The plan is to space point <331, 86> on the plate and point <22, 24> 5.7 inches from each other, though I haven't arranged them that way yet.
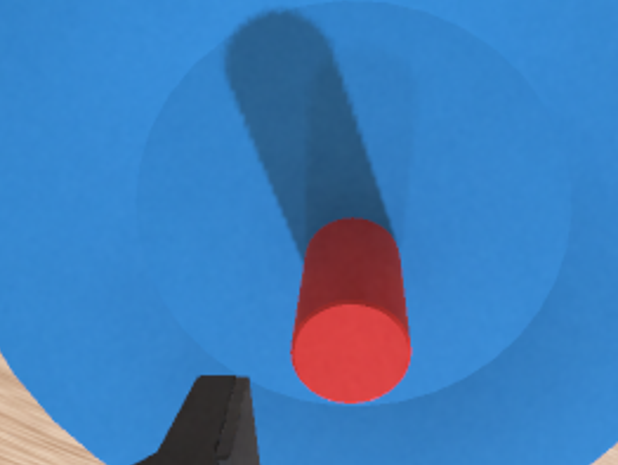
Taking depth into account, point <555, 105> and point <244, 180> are 3.7 inches apart.
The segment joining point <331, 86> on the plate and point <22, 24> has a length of 3.2 inches.
